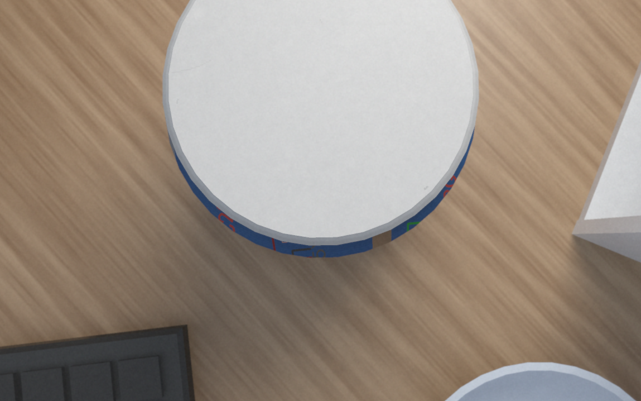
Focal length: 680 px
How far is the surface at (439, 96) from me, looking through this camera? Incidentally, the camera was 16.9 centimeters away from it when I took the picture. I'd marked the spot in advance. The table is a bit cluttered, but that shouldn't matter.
16.9 centimeters

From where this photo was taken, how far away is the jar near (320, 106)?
16.9 centimeters

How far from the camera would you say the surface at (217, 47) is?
17 centimeters

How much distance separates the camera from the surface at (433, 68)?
16.9 centimeters

